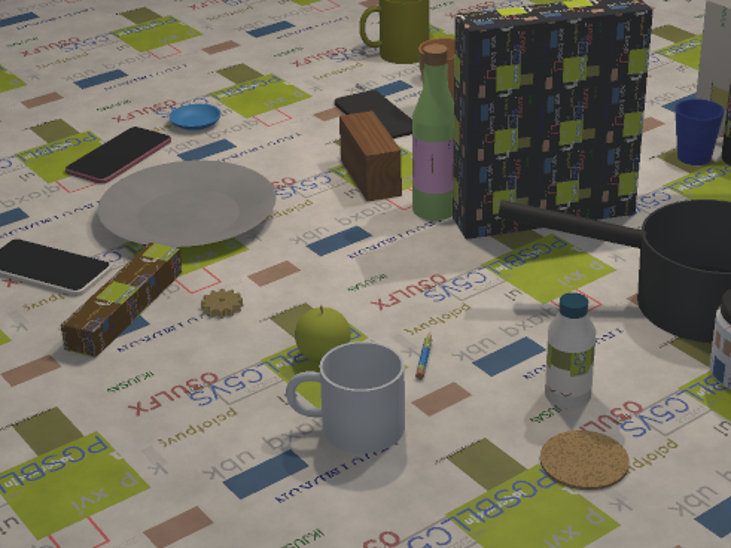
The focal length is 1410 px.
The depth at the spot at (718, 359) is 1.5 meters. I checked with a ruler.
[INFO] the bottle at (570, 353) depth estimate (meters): 1.4
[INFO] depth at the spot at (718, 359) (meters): 1.5
